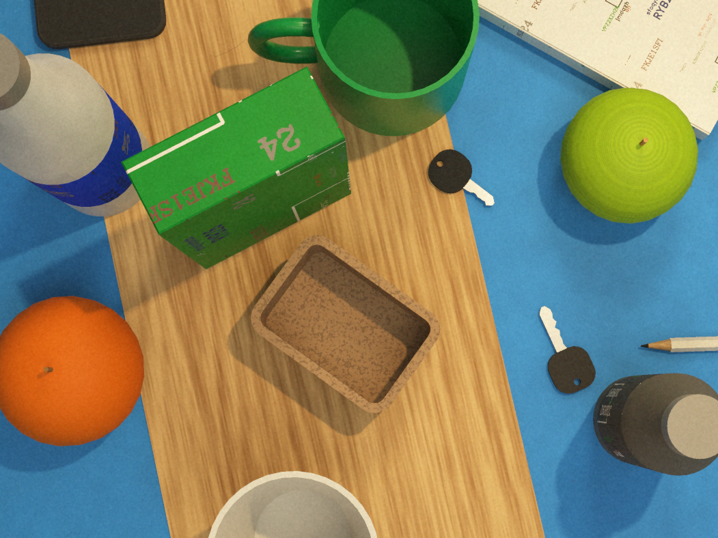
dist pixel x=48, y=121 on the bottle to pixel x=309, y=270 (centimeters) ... 20.9
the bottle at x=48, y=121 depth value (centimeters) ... 57.6
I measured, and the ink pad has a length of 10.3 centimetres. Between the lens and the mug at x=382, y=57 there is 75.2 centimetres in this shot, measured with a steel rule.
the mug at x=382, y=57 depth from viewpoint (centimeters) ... 75.2
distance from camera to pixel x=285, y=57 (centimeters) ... 72.7
